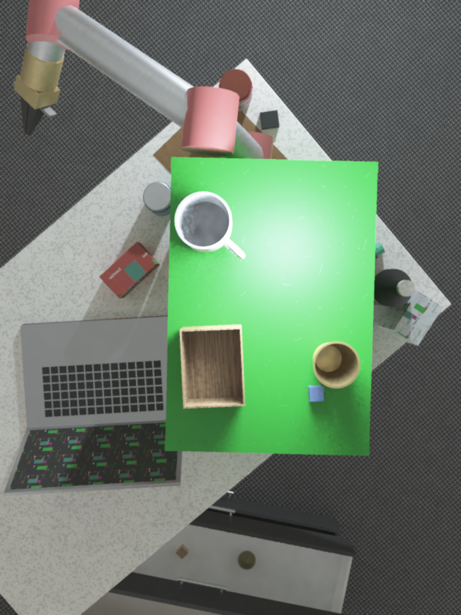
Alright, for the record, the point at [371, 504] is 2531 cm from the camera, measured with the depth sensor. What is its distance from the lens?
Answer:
2531 cm can't be right. It looks like about 2531 mm.
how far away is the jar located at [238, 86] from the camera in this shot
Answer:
Around 1590 mm
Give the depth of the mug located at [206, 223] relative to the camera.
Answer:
Around 1156 mm
